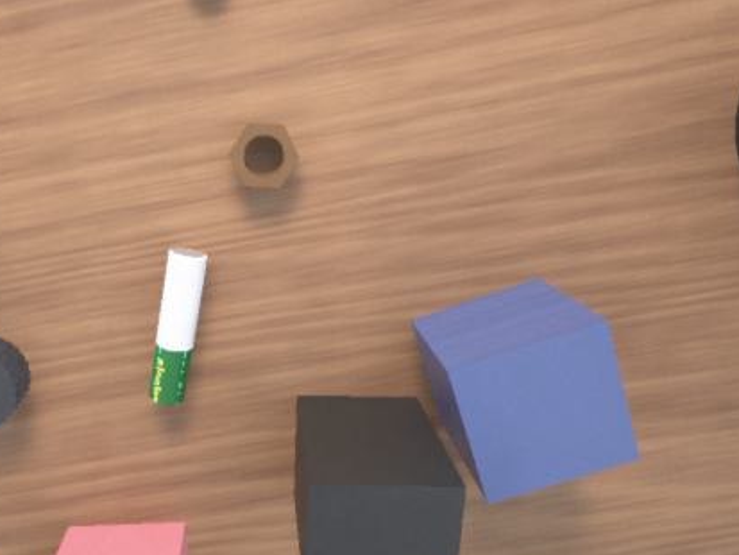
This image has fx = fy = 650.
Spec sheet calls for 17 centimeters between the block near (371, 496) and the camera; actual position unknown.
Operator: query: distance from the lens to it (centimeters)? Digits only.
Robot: 15
